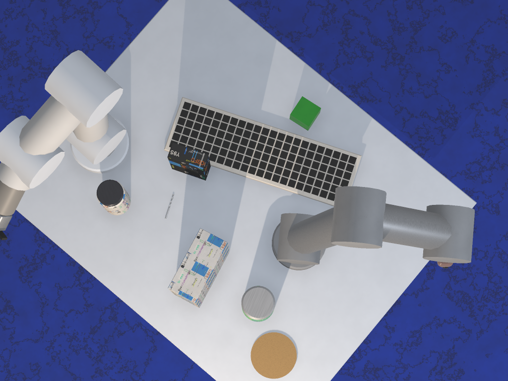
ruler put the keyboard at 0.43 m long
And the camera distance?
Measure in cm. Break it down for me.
Real size ≈ 43.0 cm (given)
Endpoints: (173, 123), (353, 182)
Size in the image = sqrt((353 - 173)^2 + (182 - 123)^2) = 189 px
Focal length ≈ 1260 px
Depth = focal length * real size / size in the image = 1260 * 43.0 / 189 = 286.7 cm
